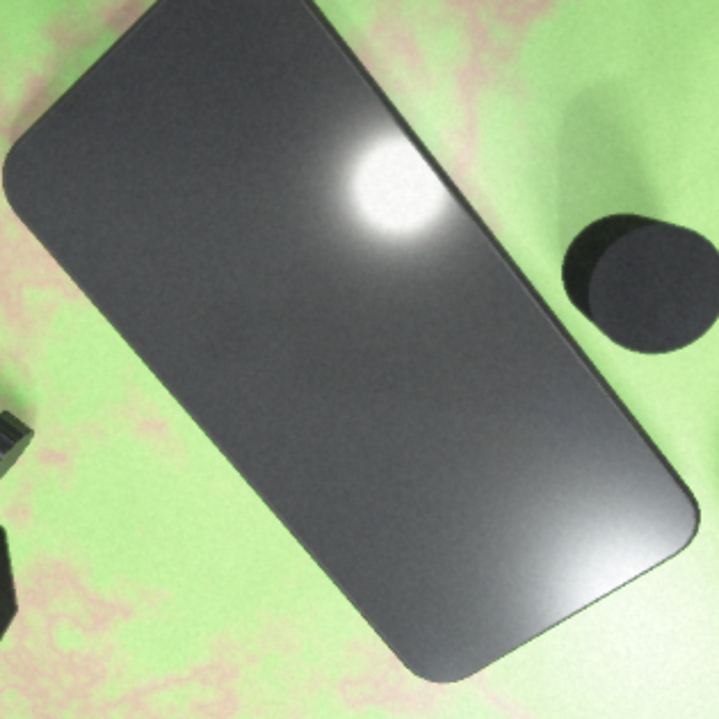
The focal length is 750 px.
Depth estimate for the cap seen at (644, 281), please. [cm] 13.2 cm
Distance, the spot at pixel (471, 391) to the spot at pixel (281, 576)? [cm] 6.6 cm
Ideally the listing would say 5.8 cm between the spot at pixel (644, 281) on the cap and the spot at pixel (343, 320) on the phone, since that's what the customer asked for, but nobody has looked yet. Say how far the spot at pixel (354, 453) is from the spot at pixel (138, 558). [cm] 6.3 cm
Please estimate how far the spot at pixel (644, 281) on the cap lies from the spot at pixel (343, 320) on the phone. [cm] 5.6 cm
